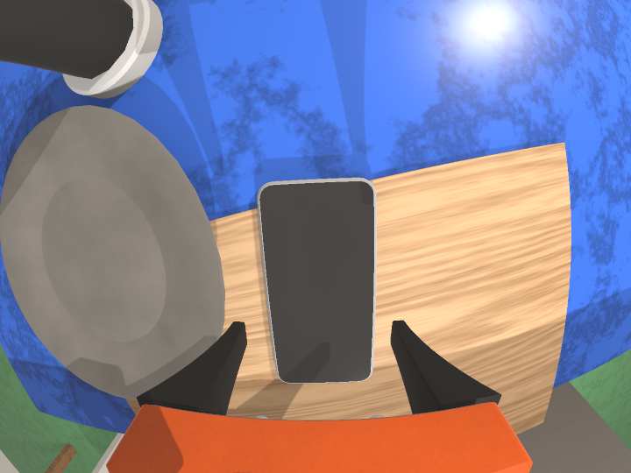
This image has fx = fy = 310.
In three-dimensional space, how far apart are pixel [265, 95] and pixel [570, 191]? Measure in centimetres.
24.8 centimeters.
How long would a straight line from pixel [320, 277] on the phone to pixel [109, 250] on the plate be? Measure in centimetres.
16.7 centimeters.
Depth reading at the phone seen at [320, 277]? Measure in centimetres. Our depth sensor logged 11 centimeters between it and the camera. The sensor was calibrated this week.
11 centimeters.
